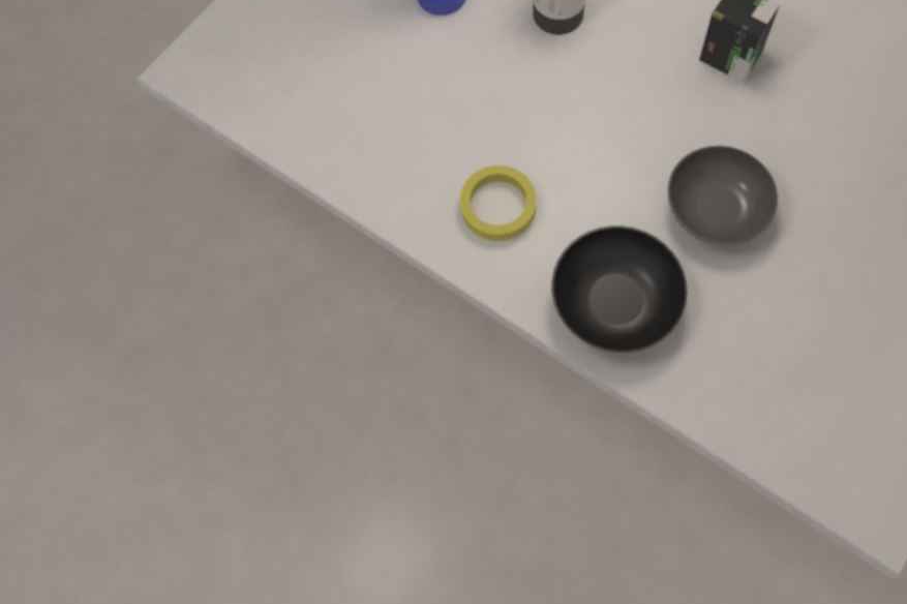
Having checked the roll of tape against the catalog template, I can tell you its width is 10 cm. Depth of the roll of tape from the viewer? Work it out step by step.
Actual span = 10.0 cm (from the question)
Endpoints: (460, 203), (536, 203)
Span in the image = 536 - 460 = 76 px
Focal length ≈ 1100 px
Distance from the camera = focal length · actual span / span in the image = 1100 · 10.0 / 76 = 144.7 cm
